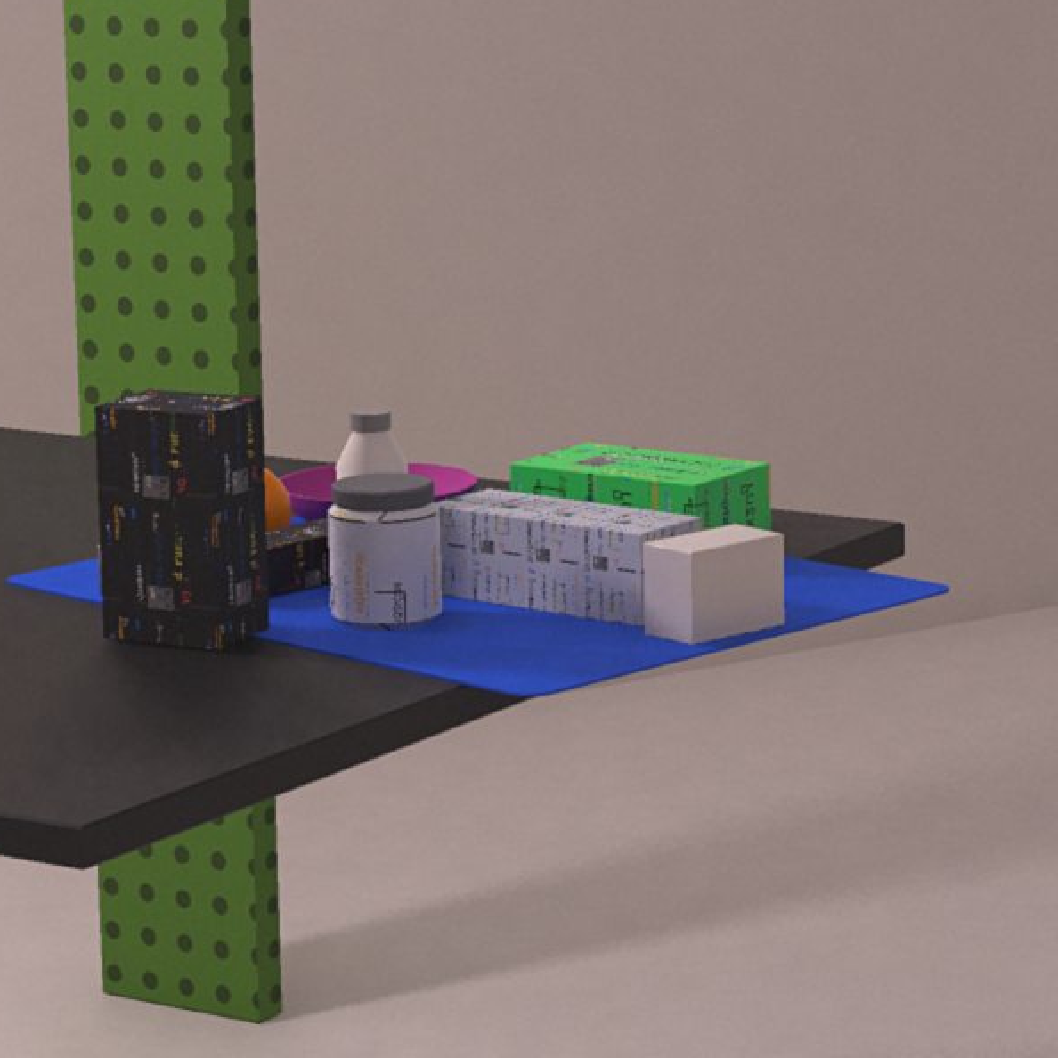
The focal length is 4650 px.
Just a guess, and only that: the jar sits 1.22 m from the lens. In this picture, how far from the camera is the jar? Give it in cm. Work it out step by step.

Real size ≈ 7.6 cm
Opposite edges: (330, 552), (439, 549)
Size in the image = sqrt((439 - 330)^2 + (552 - 549)^2) = 109 px
Depth = focal length * real size / size in the image = 4650 * 7.6 / 109 = 324.2 cm
